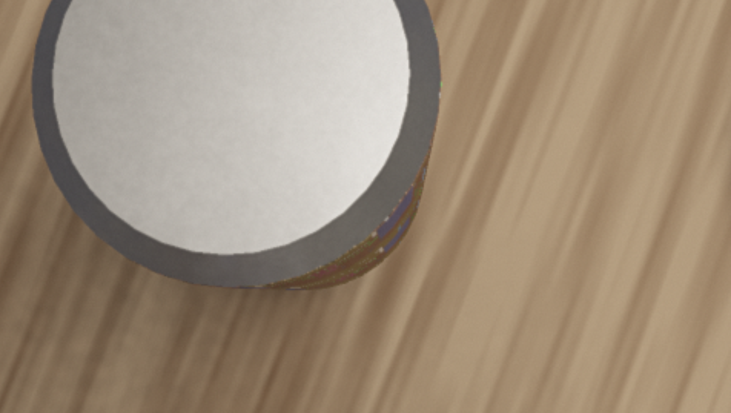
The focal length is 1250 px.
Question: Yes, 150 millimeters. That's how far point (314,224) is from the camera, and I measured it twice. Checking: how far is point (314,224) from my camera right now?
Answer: 150 millimeters.

